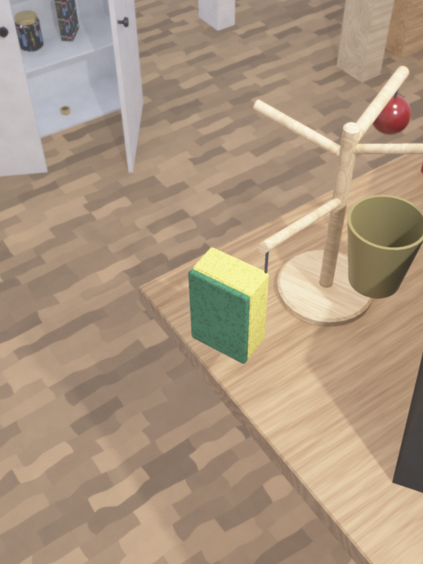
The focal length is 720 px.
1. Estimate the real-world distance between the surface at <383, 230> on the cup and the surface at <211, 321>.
21.4 centimeters
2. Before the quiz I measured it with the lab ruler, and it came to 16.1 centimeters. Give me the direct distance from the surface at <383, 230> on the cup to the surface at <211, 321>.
16.1 centimeters
